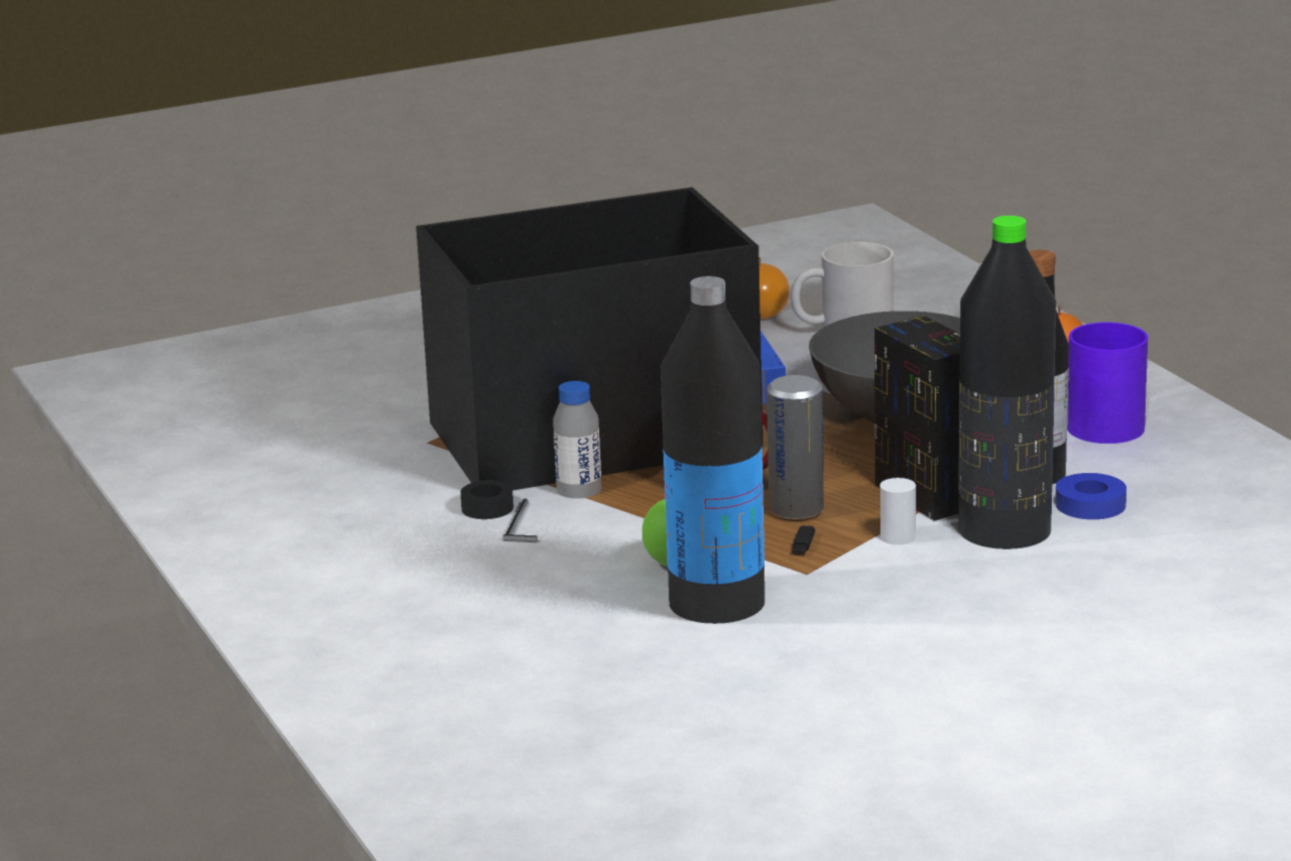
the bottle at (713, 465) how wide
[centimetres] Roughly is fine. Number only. 9
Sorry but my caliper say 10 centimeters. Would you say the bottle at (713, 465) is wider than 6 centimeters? Yes.
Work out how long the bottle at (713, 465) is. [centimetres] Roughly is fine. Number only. 37
